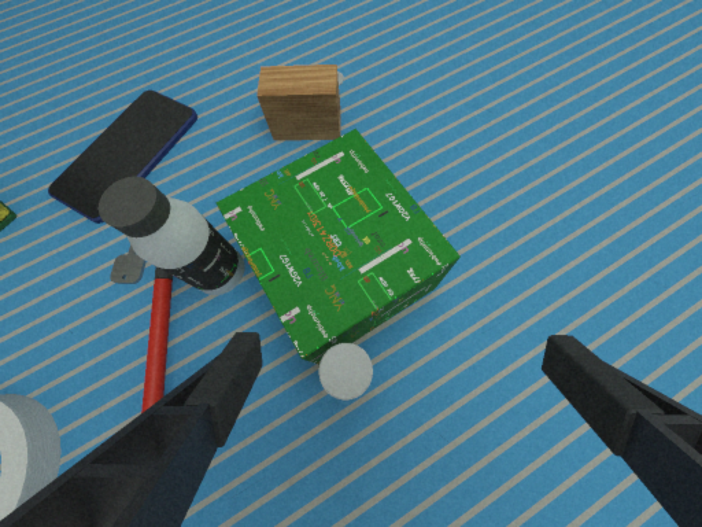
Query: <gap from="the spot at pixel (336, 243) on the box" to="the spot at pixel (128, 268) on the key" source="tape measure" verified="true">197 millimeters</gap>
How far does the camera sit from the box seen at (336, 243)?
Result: The camera is 192 millimeters from the box seen at (336, 243).
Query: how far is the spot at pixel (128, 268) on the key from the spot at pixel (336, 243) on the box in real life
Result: Using the given value, 197 millimeters.
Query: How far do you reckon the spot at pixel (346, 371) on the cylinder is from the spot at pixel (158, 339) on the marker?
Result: I get 162 millimeters.
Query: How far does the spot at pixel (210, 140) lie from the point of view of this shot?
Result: 317 millimeters from the camera.
